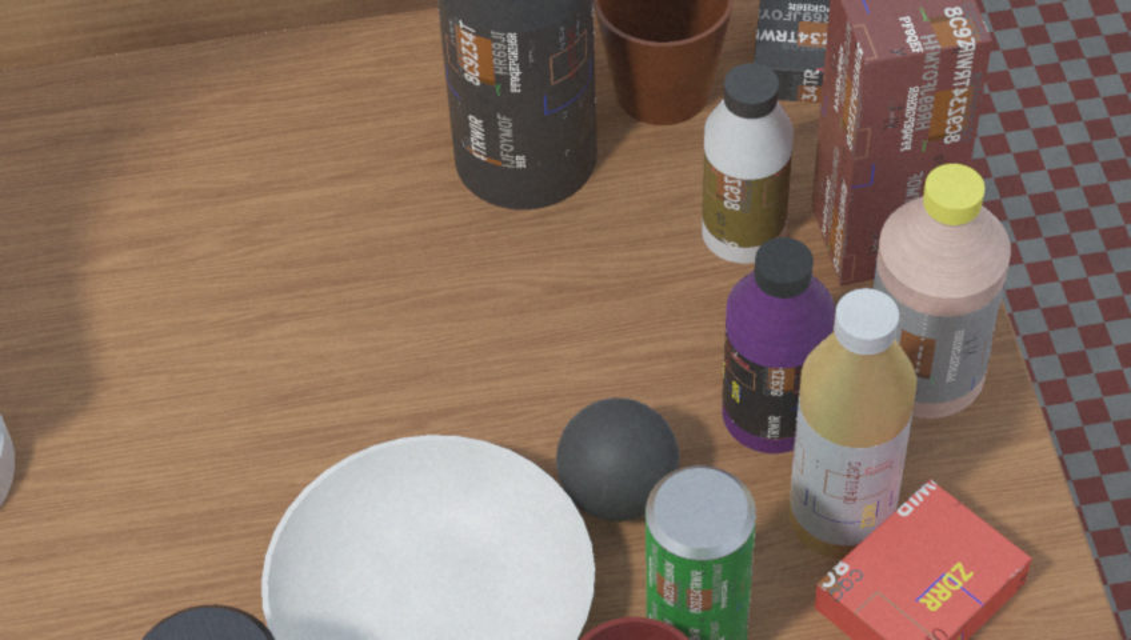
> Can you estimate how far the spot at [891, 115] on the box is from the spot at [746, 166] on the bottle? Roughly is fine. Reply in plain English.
My estimate is 0.1 m.
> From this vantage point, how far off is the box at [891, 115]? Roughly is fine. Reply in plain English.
That's 1.2 m.
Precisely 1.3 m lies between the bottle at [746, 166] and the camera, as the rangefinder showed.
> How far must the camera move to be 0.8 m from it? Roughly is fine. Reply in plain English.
Going by the figure you gave, it's 0.5 m.
